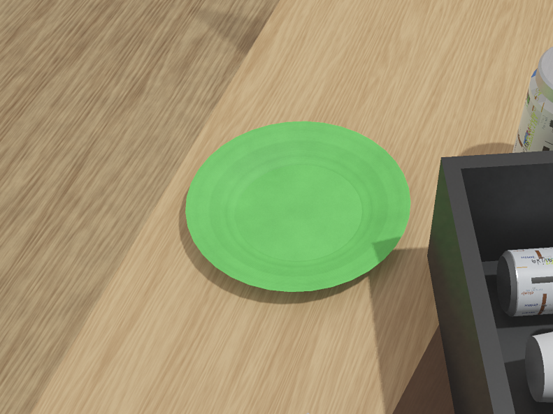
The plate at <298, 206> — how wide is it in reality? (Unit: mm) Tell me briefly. Close to 197mm.
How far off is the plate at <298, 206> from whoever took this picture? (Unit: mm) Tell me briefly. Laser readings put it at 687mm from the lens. 687mm from the camera.
